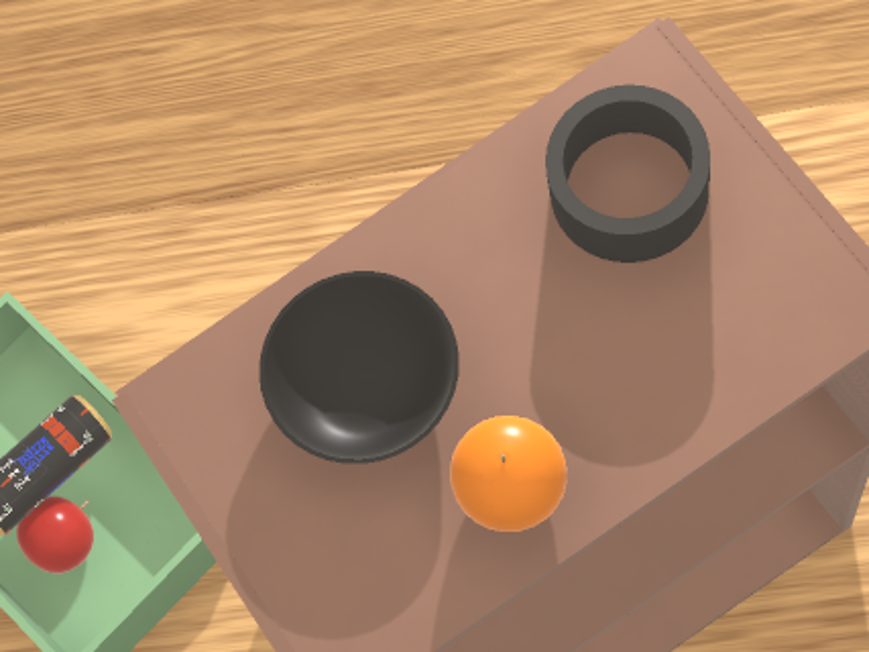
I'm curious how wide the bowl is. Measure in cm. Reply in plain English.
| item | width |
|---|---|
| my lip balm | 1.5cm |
12cm, roughly.
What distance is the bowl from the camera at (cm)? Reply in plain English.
Roughly 125cm from the viewpoint.
